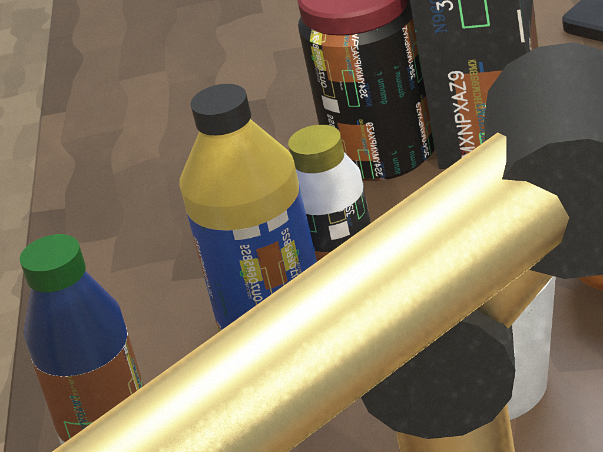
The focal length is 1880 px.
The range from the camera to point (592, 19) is 1.27m.
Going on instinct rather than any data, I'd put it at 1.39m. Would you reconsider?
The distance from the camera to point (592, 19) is 1.27m.
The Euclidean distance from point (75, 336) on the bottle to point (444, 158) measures 0.33m.
